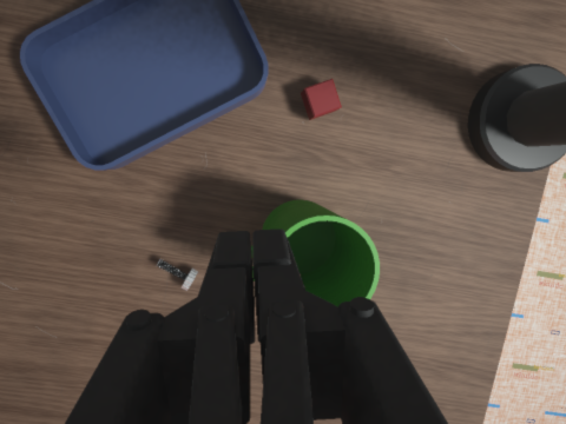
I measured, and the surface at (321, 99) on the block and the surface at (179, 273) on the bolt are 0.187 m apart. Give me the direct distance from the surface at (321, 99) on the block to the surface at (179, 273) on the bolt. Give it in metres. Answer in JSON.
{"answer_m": 0.187}
